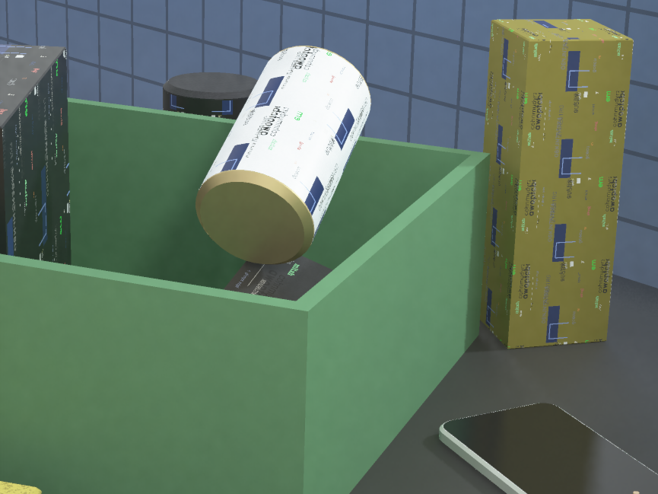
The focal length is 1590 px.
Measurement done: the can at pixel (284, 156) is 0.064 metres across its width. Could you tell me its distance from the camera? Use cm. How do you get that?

True span ~ 6.4 cm (from the question)
Endpoints: (232, 128), (339, 181)
Span in the image = sqrt((339 - 232)**2 + (181 - 128)**2) = 119 px
Distance from the camera = focal length * true span / span in the image = 1590 * 6.4 / 119 = 85.5 cm
